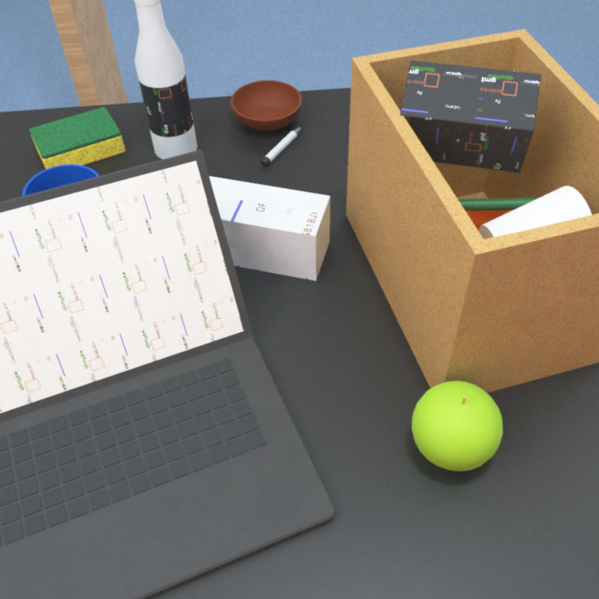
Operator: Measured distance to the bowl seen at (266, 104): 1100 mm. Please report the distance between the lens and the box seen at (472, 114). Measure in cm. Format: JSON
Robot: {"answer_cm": 68.3}
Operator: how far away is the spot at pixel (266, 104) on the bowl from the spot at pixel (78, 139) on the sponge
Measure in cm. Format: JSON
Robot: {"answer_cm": 29.1}
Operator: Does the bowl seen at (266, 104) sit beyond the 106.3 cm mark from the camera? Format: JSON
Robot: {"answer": true}
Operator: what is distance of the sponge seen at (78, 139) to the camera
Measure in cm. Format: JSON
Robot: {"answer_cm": 100.2}
